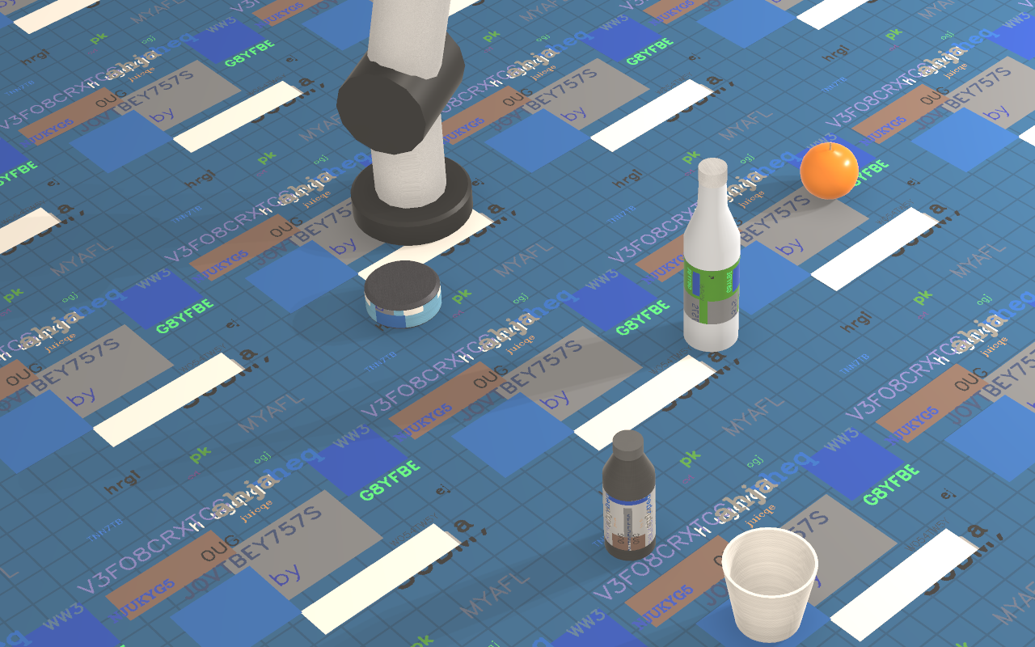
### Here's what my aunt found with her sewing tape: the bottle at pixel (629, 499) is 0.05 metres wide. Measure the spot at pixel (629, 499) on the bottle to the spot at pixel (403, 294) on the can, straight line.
0.44 metres

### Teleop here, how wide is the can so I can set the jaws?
0.08 metres

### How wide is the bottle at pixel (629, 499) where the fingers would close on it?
0.05 metres

